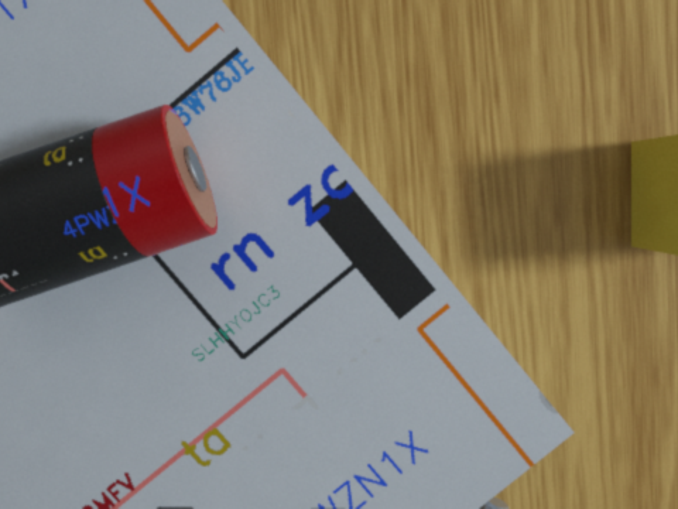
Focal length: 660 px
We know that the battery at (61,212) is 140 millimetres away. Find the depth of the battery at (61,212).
That's given as 140 millimetres.
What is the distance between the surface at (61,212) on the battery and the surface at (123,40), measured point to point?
53 millimetres
